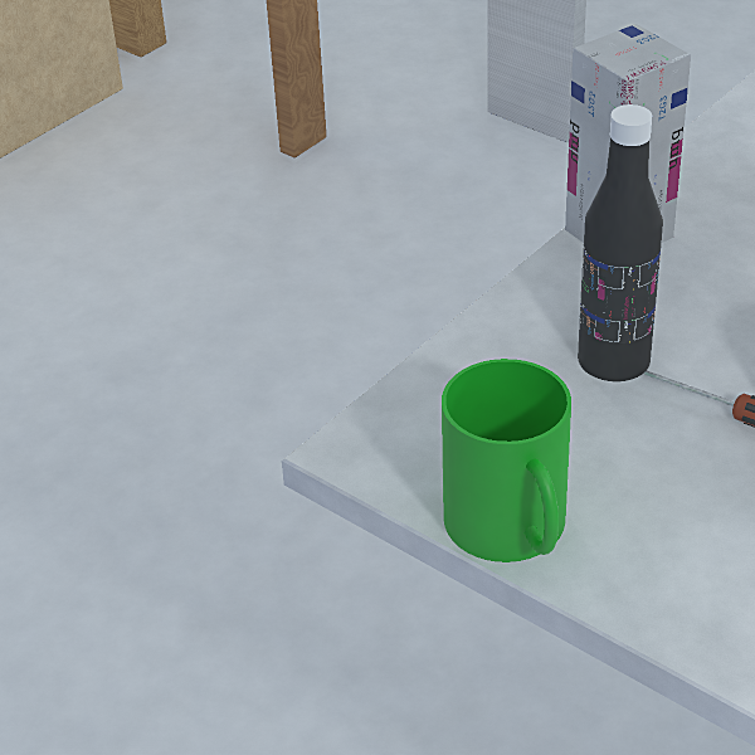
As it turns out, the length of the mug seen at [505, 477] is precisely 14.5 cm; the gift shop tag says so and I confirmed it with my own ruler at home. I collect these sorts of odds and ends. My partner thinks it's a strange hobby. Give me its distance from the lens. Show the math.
True size = 14.5 cm, as given
Endpoints: (506, 359), (506, 561)
Apparent size = 561 - 359 = 202 px
Focal length: about 1610 px
Depth = focal length * true size / apparent size = 1610 * 14.5 / 202 = 115.6 cm
